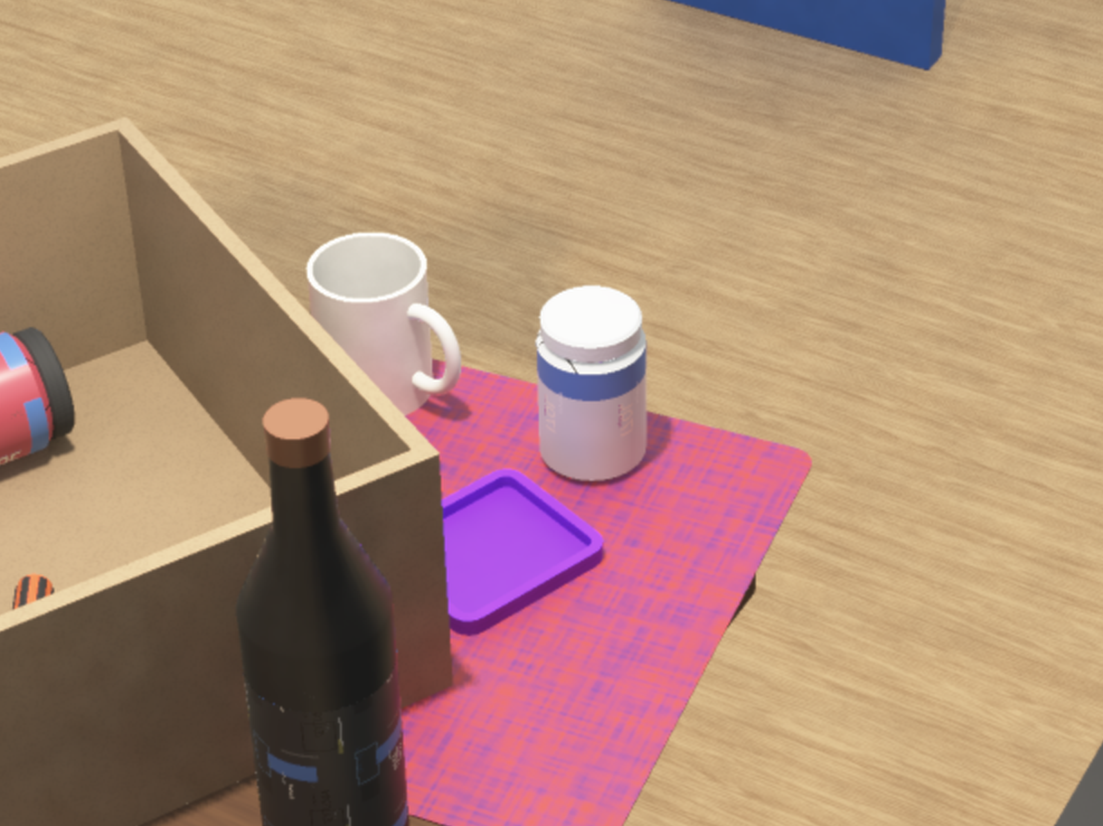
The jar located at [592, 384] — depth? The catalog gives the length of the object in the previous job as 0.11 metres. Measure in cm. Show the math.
Real span ≈ 12.0 cm
Edges: (591, 286), (591, 479)
Span in pixels = 479 − 286 = 193 px
Focal length ≈ 2620 px
Distance from the camera = focal length × real span / span in pixels = 2620 × 12.0 / 193 = 162.9 cm
